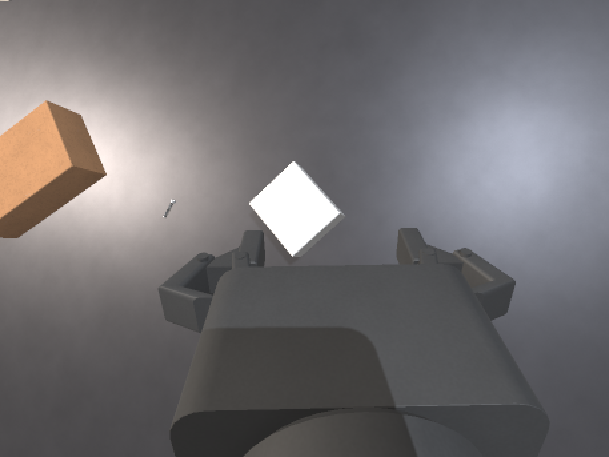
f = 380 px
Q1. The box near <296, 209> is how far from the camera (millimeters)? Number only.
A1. 391

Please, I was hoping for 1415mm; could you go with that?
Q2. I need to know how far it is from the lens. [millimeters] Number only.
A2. 391

